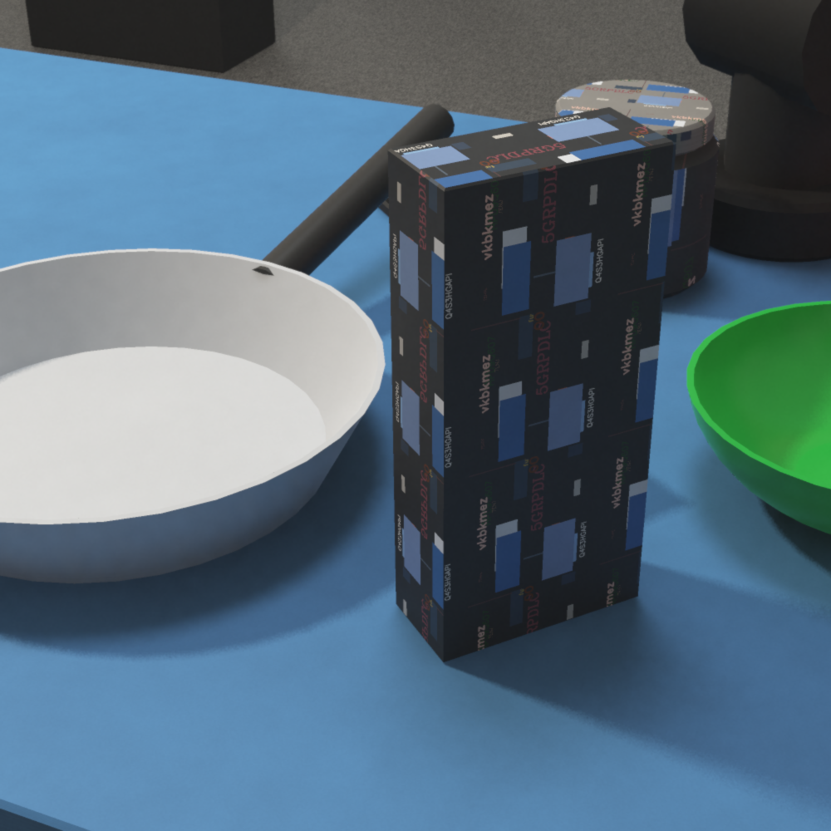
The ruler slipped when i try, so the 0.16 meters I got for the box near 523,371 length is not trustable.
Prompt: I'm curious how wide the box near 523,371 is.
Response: 0.093 meters wide.

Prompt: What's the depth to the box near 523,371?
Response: I'd say 0.505 meters.

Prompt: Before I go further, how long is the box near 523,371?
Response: 0.188 meters, roughly.

